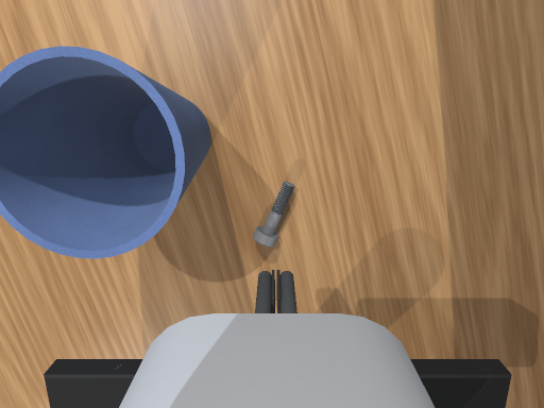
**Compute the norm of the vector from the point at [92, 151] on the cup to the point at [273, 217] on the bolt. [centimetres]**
Approximately 11 cm

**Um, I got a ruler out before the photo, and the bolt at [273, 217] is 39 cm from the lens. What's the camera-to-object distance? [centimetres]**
39 cm

